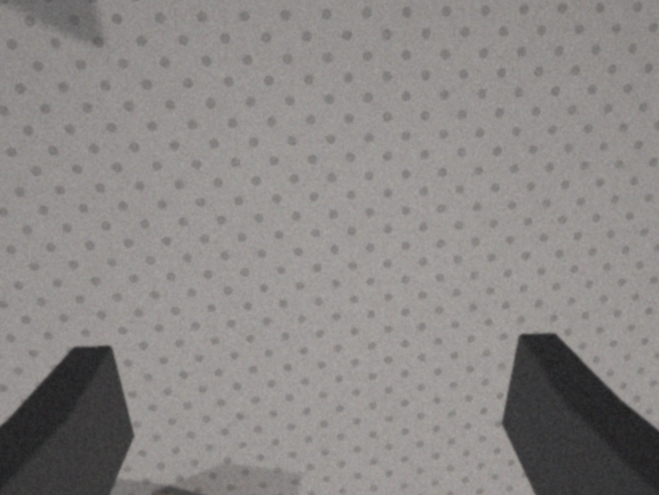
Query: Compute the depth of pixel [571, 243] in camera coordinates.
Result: Approximately 0.249 m.
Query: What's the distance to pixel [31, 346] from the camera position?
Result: That's 0.239 m.
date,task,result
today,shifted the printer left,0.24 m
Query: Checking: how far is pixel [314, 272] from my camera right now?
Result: It's about 0.241 m away.
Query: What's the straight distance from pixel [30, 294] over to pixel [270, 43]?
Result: 0.166 m or so.
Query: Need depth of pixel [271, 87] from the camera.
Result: It's 0.216 m away.
